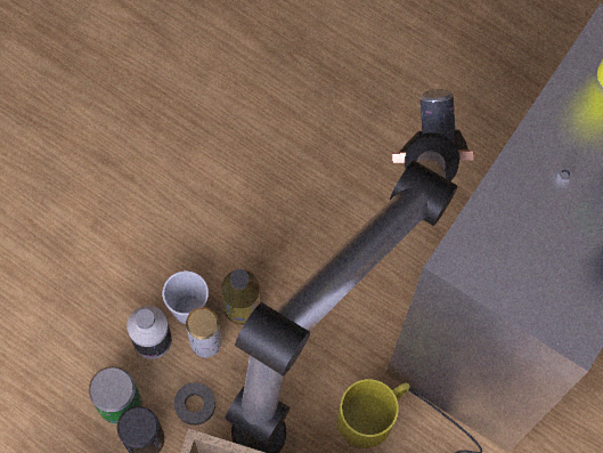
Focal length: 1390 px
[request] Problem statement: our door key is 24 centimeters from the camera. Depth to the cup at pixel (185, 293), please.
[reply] About 234 centimeters.
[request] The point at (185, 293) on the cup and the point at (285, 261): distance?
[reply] 18 centimeters or so.
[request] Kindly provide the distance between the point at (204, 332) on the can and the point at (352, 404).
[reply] ~29 centimeters
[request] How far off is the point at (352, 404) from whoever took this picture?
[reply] Looks like 230 centimeters.
